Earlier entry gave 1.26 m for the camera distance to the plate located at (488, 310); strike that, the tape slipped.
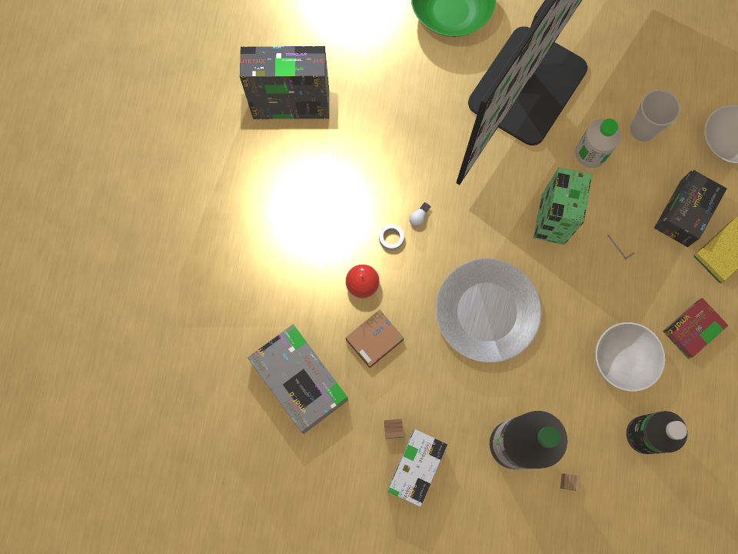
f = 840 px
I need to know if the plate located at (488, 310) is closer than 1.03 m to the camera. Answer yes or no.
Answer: no
